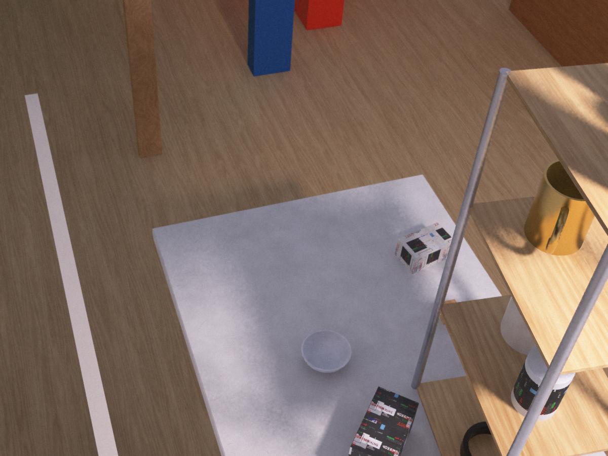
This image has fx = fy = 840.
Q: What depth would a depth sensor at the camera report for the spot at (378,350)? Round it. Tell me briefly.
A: Close to 145cm.
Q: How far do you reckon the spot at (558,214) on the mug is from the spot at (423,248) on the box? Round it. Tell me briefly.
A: Straight line: 57cm.
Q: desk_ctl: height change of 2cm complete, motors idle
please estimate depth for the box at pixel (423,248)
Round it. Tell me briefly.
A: It's 157cm away.
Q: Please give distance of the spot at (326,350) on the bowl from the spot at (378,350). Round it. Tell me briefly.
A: 9cm
